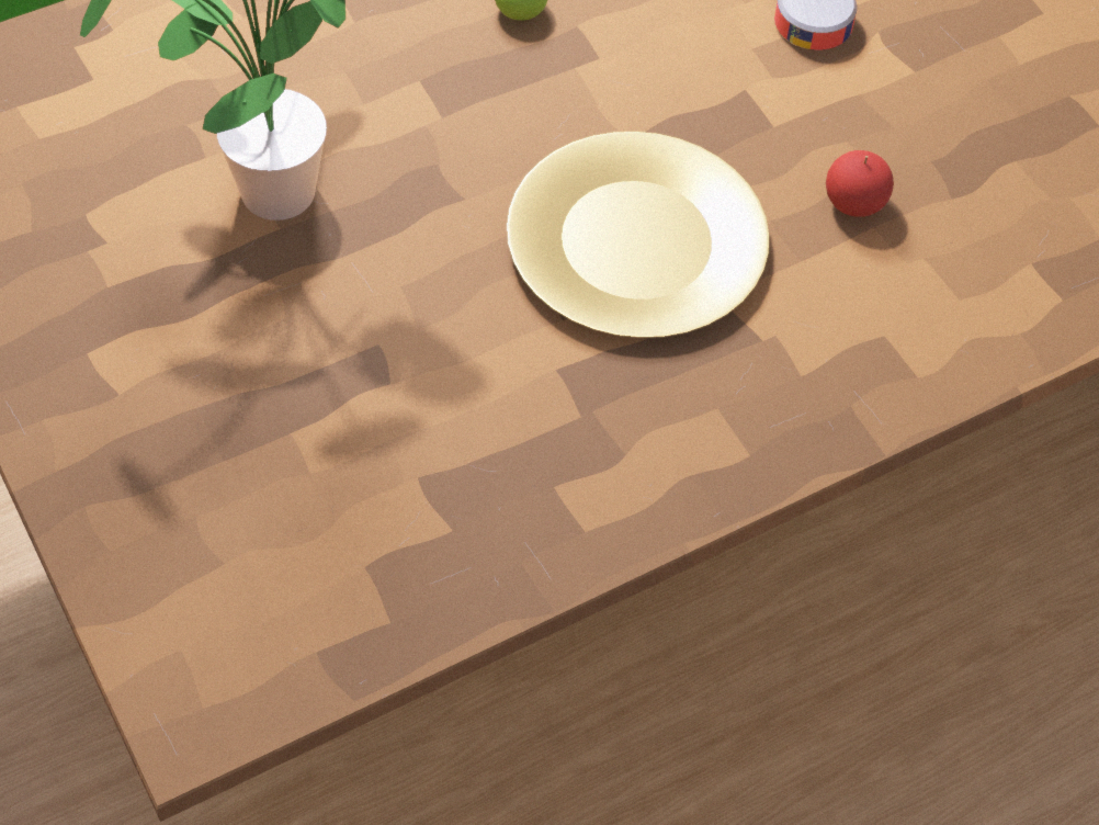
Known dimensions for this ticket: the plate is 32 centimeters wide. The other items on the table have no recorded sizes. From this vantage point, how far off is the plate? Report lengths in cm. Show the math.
Real size ≈ 32.0 cm, as given
Edge pixels: (508, 234), (768, 234)
Apparent size = 768 - 508 = 260 px
Focal length ≈ 1970 px
Distance = focal length * real size / apparent size = 1970 * 32.0 / 260 = 242.5 cm
